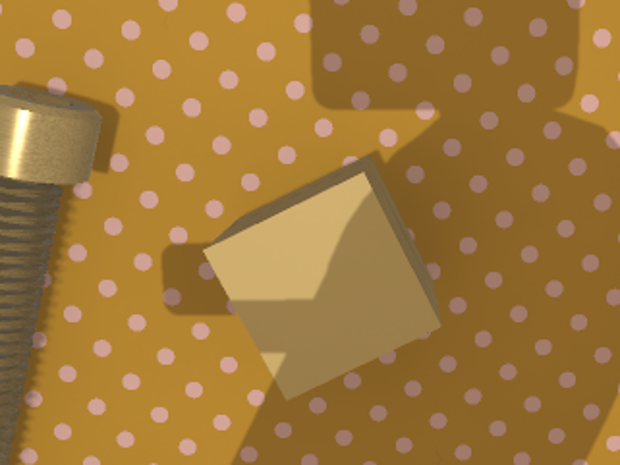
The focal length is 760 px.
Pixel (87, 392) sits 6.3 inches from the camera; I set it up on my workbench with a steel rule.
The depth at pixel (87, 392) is 6.3 inches.
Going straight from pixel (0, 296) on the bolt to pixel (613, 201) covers 4.4 inches.
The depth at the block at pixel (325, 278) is 4.8 inches.
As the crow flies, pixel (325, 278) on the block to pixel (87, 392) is 2.5 inches.
